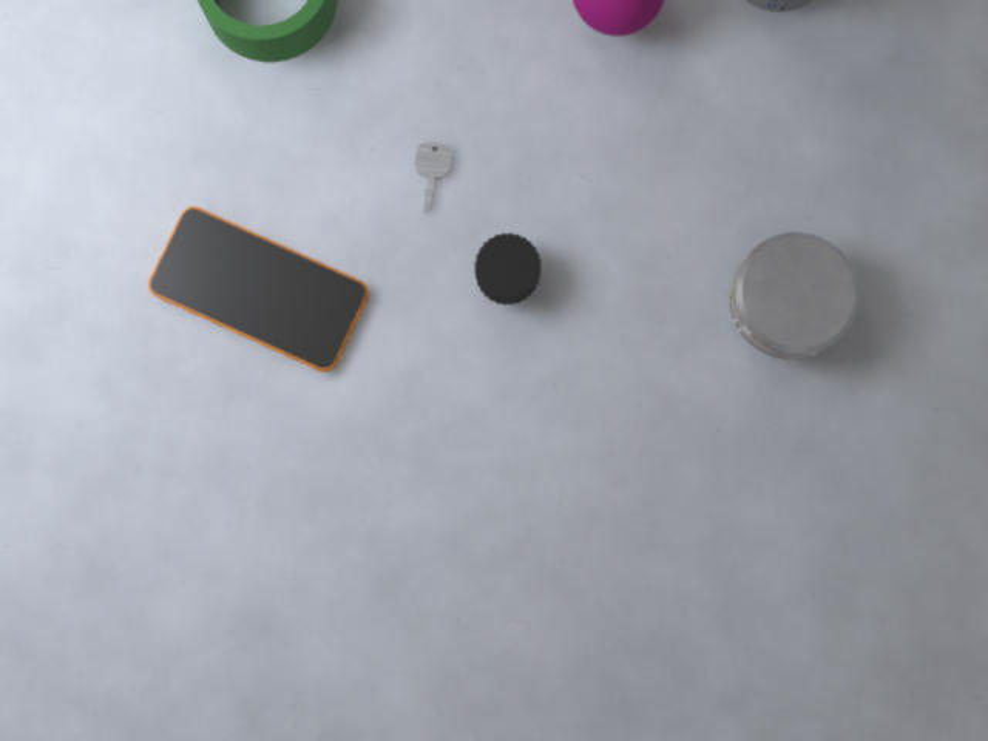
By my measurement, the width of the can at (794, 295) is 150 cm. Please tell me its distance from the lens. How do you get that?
150 cm can't be right, so I'll go by the picture.
Physical size ≈ 8.8 cm
Endpoints: (748, 342), (840, 250)
Size in pixels = √((840 − 748)² + (342 − 250)²) = 130 px
Focal length ≈ 1520 px
Distance = focal length × physical size ÷ size in pixels = 1520 × 8.8 ÷ 130 = 102.9 cm
